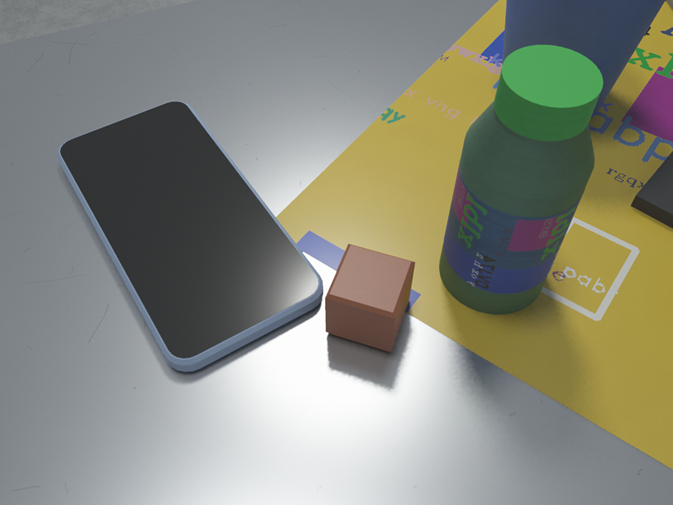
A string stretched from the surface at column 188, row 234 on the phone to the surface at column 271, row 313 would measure 5.4 cm.
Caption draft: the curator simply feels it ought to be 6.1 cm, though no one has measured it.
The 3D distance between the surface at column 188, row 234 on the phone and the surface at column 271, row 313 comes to 5.4 cm.
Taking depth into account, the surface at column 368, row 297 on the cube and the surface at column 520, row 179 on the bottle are 6.8 cm apart.
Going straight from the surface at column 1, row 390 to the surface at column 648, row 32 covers 37.6 cm.
